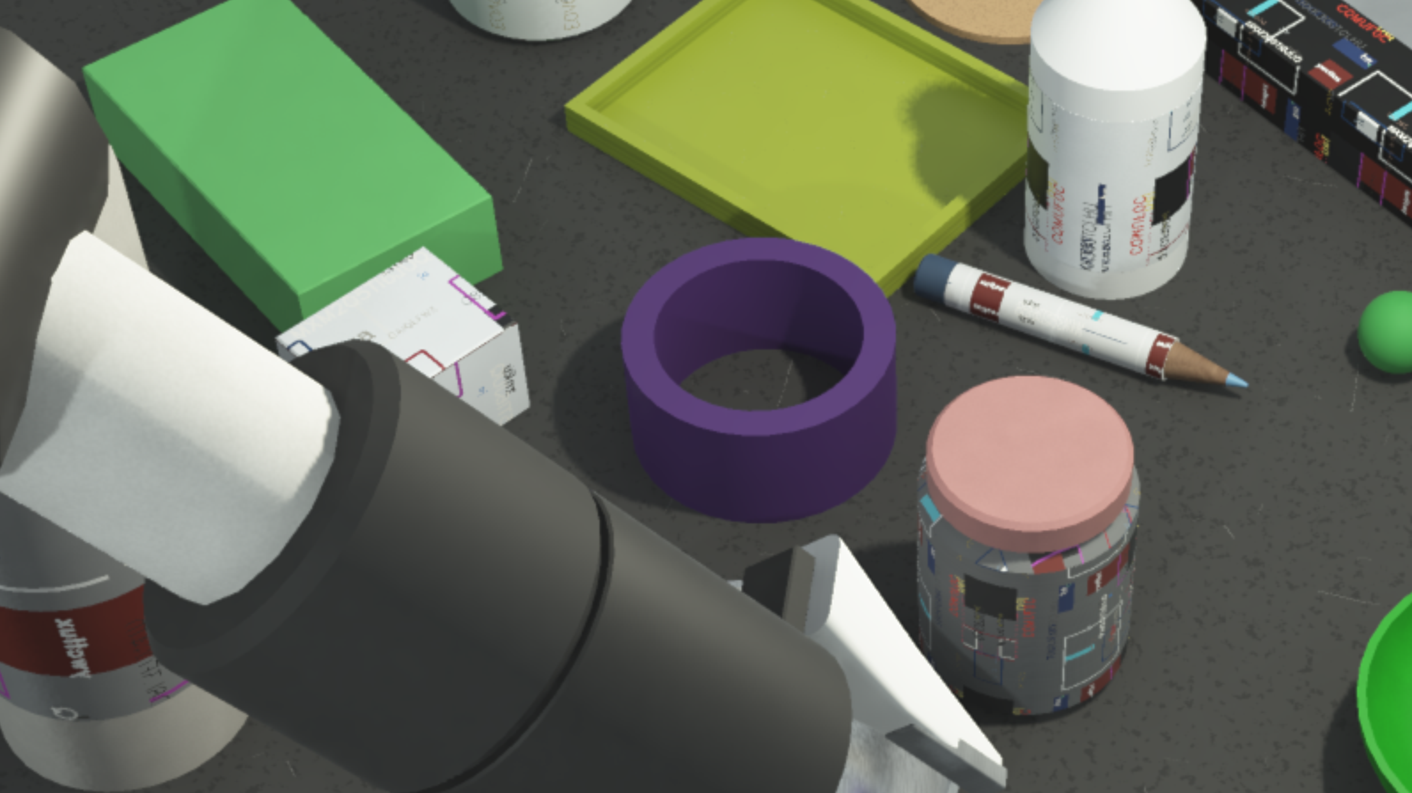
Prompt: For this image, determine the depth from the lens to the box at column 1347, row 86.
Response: 122.5cm

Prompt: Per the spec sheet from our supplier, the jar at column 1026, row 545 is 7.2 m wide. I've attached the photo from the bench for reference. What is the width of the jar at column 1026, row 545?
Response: 7.2 m can't be right. It looks like about 7.2cm.

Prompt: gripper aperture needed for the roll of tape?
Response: 9.5cm

